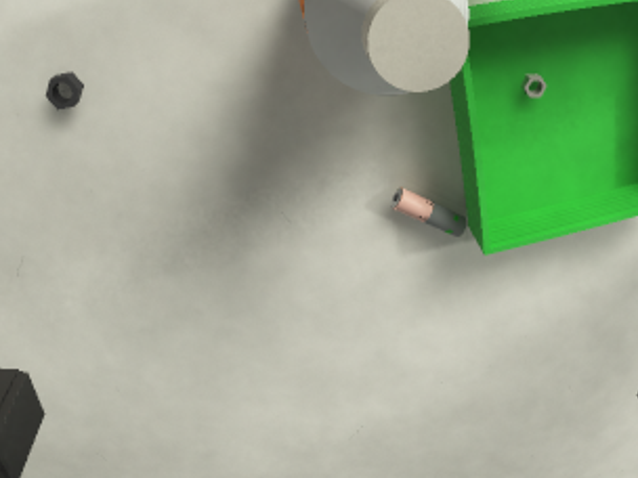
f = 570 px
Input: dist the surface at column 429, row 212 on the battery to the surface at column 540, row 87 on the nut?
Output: 10.5 cm.
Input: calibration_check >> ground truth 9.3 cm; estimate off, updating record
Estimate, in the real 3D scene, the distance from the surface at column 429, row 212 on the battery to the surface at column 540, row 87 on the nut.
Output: 9.3 cm.
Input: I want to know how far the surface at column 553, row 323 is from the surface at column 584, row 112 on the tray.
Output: 15.5 cm.
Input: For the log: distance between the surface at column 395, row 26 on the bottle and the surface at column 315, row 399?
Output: 31.4 cm.
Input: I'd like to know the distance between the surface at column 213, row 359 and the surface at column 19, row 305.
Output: 13.6 cm.
